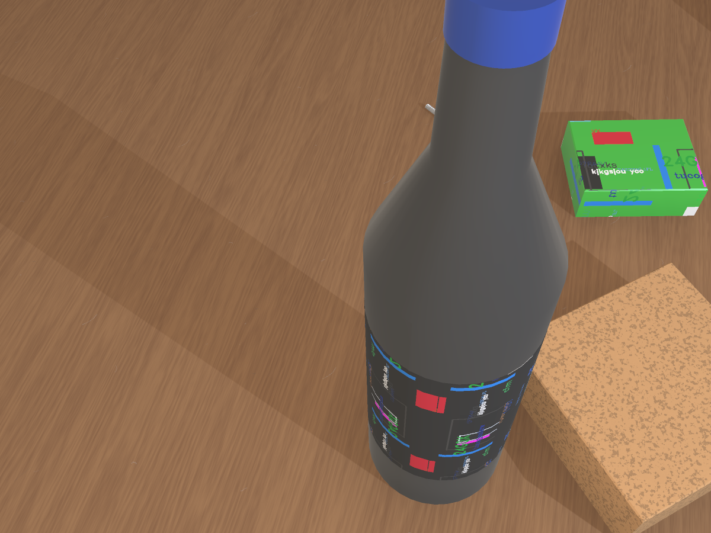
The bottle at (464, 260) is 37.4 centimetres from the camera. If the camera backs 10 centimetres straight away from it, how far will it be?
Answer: 47.4 centimetres.
